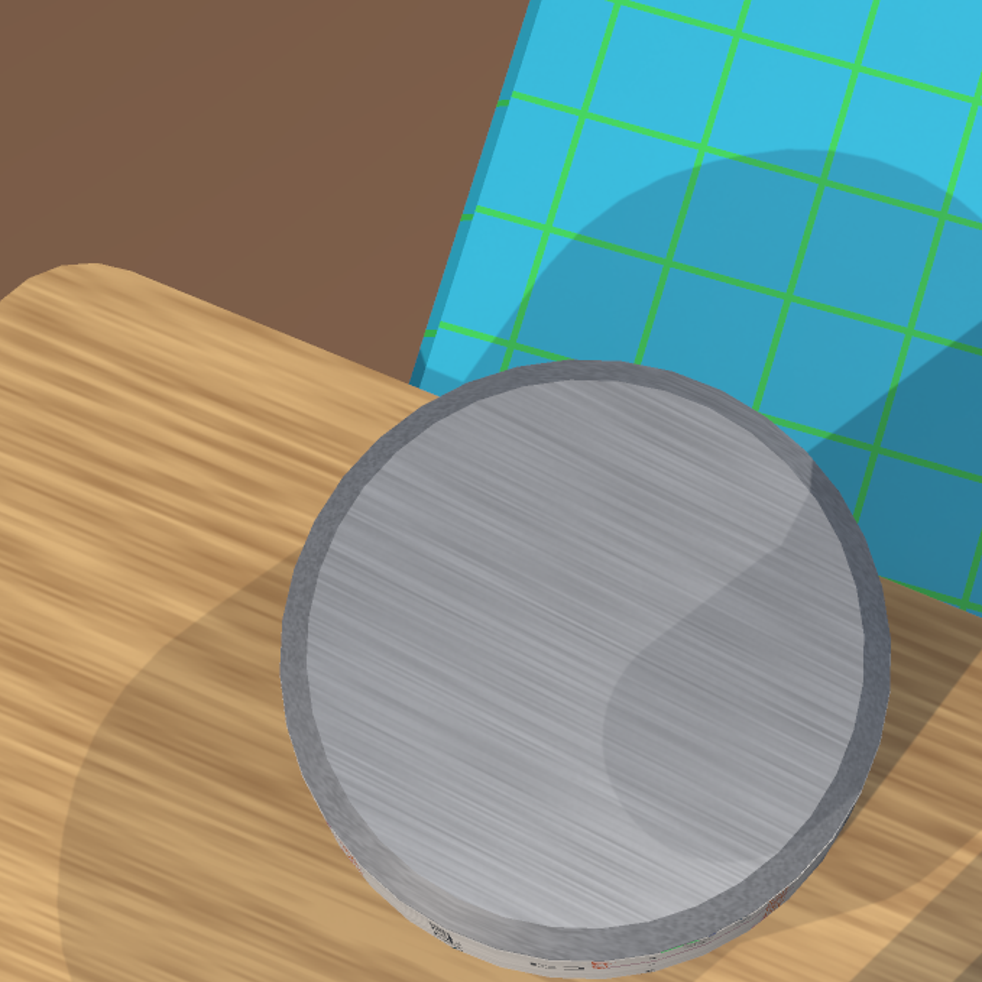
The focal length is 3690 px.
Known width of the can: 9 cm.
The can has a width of 9 cm.
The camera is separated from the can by 54 cm.
